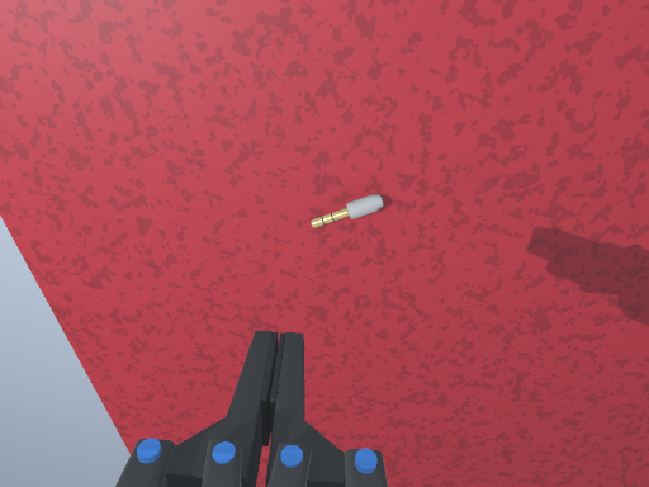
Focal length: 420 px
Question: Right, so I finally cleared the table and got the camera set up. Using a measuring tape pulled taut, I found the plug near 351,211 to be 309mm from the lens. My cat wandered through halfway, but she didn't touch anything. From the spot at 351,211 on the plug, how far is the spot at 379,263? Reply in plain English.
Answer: Measured point to point, the spot at 351,211 on the plug and the spot at 379,263 are 59mm apart.

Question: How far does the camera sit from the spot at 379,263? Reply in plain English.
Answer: The depth of the spot at 379,263 is 345mm.

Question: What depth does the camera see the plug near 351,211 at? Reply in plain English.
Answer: In camera coordinates, the plug near 351,211 has a depth of 309mm.

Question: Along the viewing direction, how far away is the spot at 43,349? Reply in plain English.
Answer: In camera coordinates, the spot at 43,349 has a depth of 1447mm.

